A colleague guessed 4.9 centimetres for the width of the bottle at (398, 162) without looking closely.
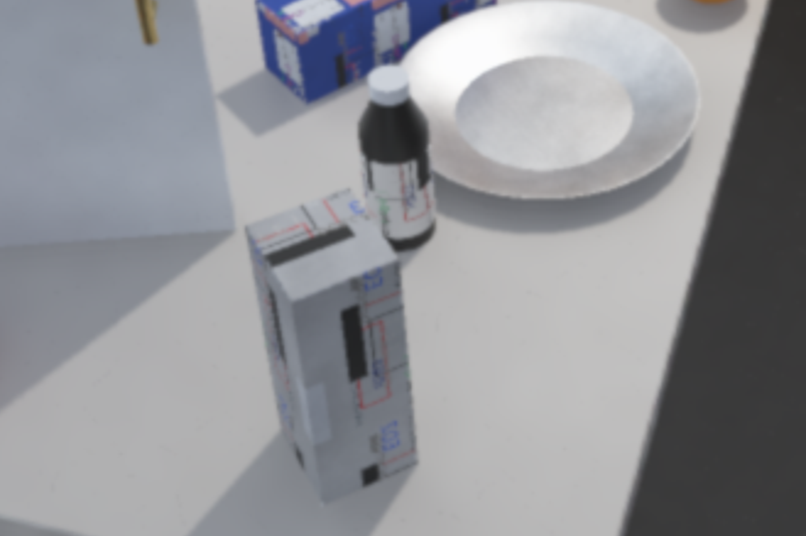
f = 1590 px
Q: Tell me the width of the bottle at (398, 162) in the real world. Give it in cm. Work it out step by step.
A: Distance from the camera ≈ 118.0 cm
Edges: (362, 161), (430, 156)
Size in the image = √((430 − 362)² + (161 − 156)²) = 68 px
True size = distance from the camera × size in the image / focal length = 118.0 × 68 / 1590 = 5.0 cm
